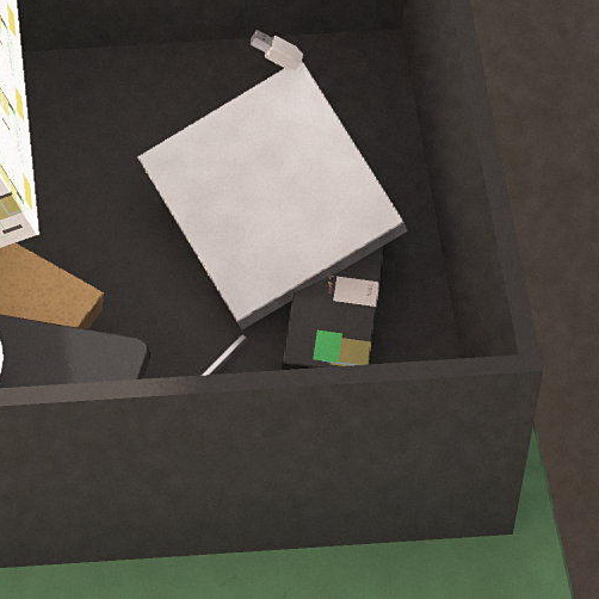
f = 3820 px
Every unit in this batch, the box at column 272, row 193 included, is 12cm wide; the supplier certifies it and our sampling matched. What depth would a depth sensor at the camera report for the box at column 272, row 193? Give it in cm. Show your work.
Actual size ≈ 12.0 cm (your figure)
Opposite edges: (189, 243), (354, 144)
Size in pixels = √((354 − 189)² + (243 − 144)²) = 192 px
Distance = focal length × actual size / size in pixels = 3820 × 12.0 / 192 = 238.8 cm
